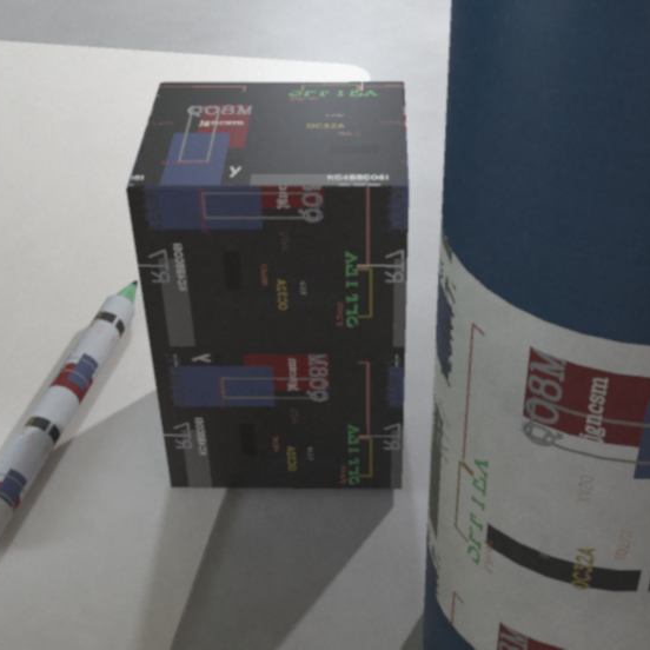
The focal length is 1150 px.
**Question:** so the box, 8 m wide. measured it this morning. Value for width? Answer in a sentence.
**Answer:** That 8 m doesn't fit this picture. I'd estimate 8 centimetres.

